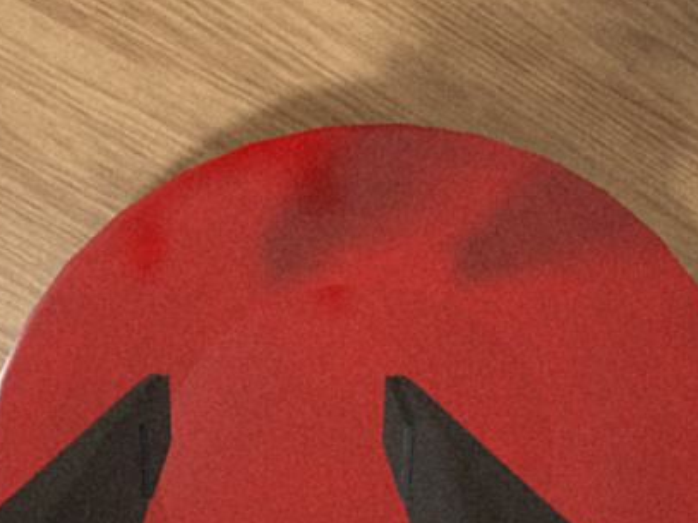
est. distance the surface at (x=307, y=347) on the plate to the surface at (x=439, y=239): 5.5 centimeters
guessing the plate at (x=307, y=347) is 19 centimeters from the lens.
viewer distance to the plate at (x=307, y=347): 18.5 centimeters
